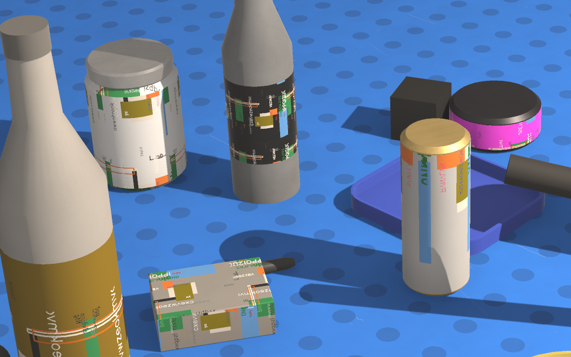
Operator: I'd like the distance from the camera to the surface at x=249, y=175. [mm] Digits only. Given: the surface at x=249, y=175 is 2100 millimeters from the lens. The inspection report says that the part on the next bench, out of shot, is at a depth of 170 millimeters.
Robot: 2100
